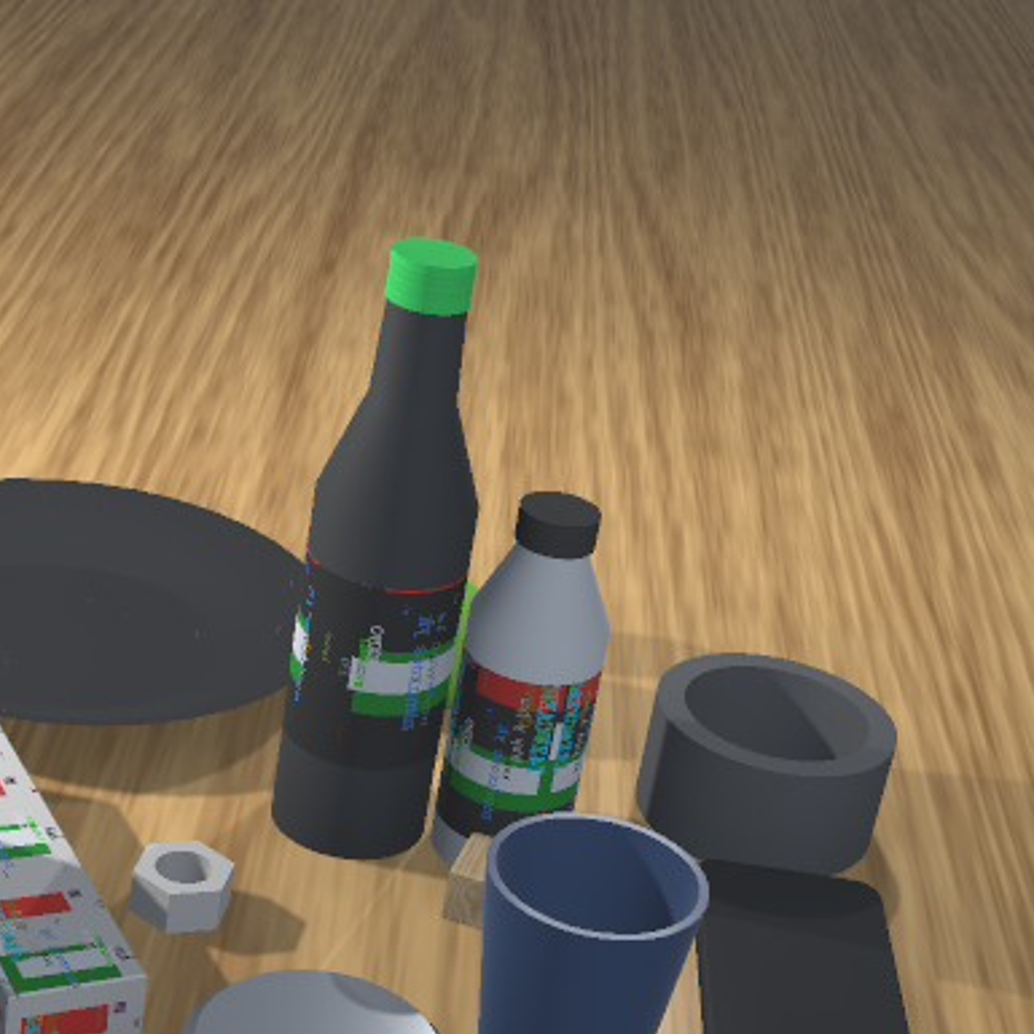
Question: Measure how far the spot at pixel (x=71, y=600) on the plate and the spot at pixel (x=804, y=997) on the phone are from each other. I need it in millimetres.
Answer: 379mm

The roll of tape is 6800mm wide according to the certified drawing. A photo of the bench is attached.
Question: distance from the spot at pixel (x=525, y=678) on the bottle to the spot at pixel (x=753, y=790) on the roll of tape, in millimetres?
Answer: 114mm

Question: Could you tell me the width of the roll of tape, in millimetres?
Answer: About 95mm, going by the photo. Is 6800mm a typo?

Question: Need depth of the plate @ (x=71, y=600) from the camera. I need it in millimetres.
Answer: 1045mm

